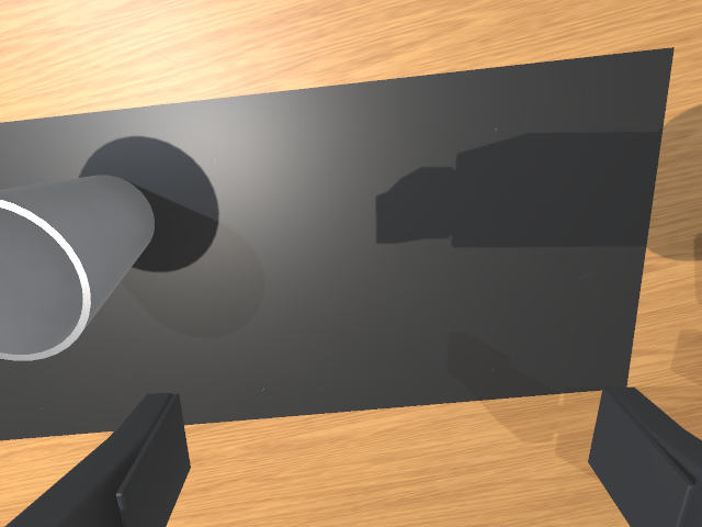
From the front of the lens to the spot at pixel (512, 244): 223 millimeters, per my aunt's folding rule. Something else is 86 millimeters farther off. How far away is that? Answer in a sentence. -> Going by the figure you gave, it's 309 millimeters.
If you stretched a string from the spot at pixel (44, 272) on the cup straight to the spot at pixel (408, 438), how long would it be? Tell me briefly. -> Straight line: 201 millimeters.
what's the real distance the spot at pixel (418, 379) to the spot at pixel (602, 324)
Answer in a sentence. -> It comes to 99 millimeters.
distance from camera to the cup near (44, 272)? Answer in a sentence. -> The depth is 194 millimeters.
